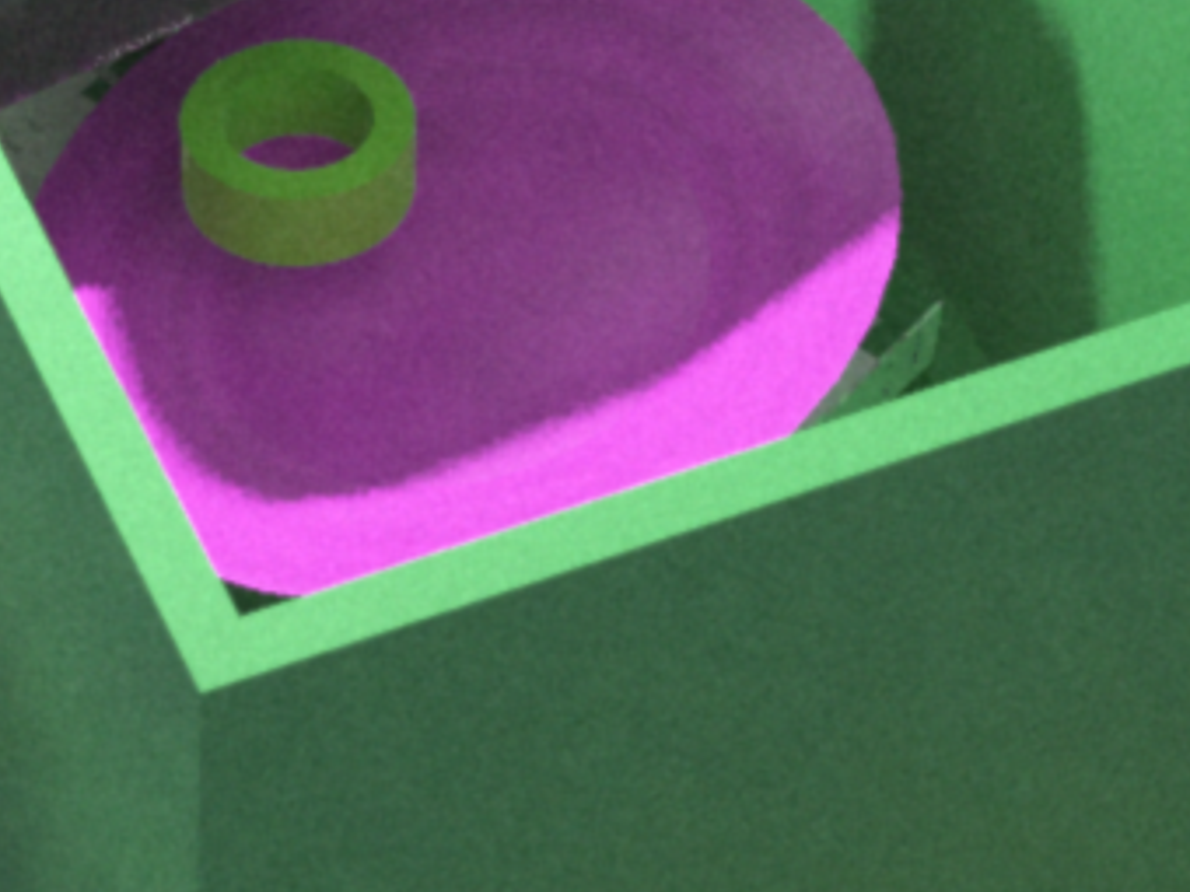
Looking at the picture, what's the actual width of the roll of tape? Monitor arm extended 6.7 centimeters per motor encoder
Maybe 4.7 centimeters.
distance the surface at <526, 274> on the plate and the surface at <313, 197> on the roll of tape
roughly 4.8 centimeters
